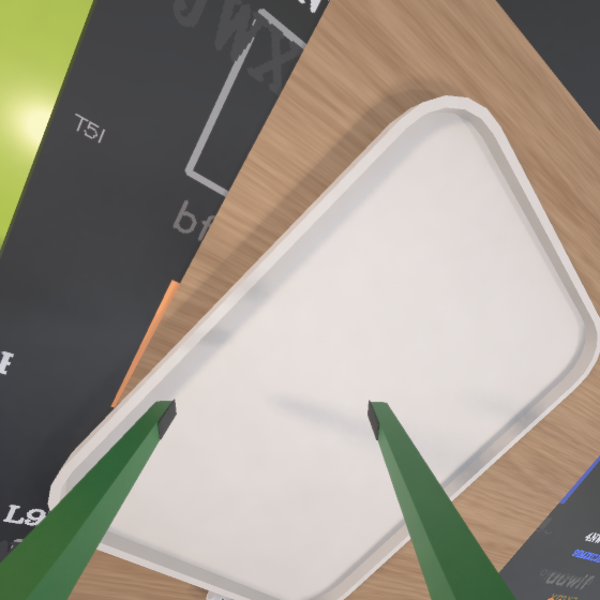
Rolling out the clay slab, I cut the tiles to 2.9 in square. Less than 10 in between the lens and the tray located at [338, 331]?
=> Yes.
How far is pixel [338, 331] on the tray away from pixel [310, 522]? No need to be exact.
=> 6 in.
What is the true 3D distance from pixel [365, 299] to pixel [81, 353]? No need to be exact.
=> 6 in.
